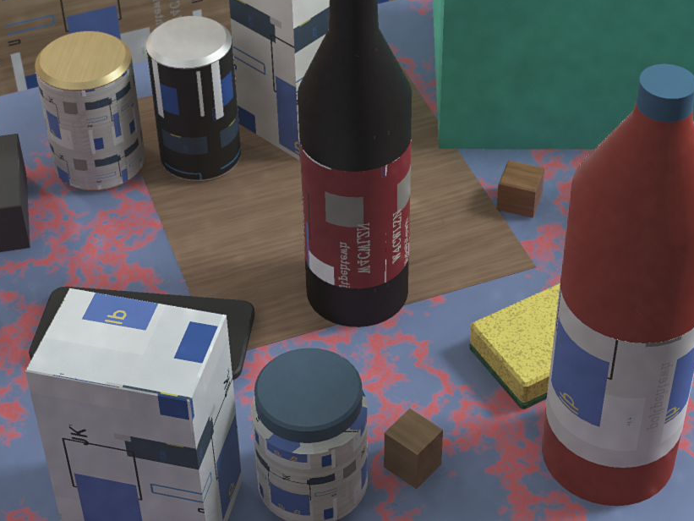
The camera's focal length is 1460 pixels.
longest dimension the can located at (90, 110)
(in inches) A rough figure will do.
5
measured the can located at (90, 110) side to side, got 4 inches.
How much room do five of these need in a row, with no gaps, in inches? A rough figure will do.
20
